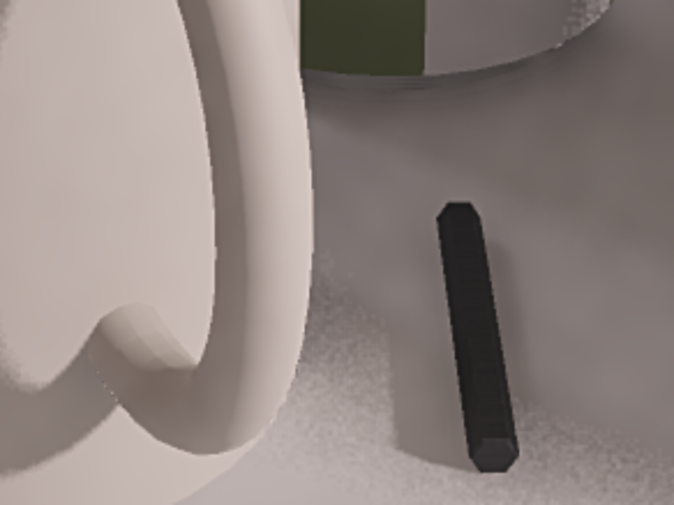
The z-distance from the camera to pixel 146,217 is 27 cm.
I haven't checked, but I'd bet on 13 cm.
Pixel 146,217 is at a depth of 27 cm.
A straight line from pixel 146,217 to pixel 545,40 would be 13 cm long.
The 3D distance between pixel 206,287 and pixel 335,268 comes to 6 cm.
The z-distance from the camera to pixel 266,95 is 22 cm.
